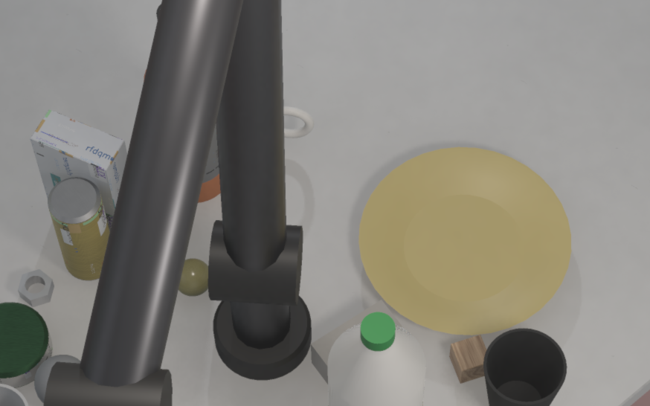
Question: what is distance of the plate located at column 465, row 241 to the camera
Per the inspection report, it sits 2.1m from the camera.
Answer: Using the given value, 2.1m.

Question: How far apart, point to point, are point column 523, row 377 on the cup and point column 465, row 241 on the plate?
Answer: I get 0.18m.

